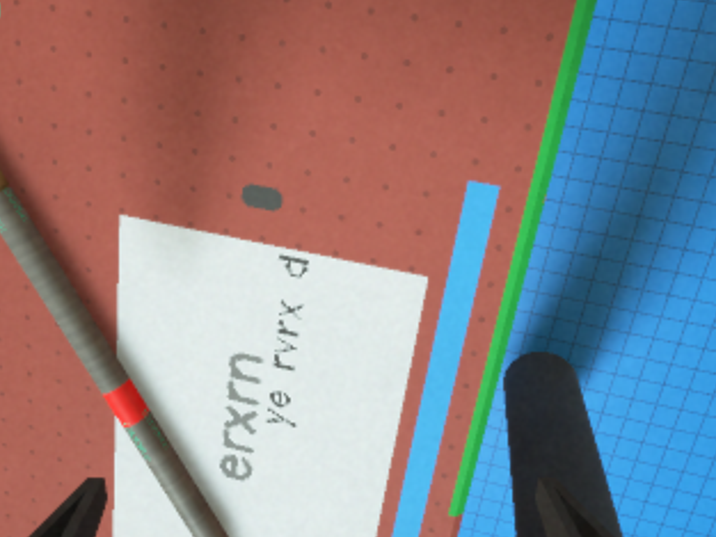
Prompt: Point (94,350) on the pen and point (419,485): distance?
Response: ~8.3 cm

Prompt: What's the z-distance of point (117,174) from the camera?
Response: ~14.1 cm

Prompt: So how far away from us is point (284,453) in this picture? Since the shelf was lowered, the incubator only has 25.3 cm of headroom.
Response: ~16 cm

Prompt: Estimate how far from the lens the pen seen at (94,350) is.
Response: ~15.1 cm

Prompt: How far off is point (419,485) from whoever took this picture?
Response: ~15.7 cm

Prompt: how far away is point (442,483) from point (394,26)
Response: ~10.3 cm

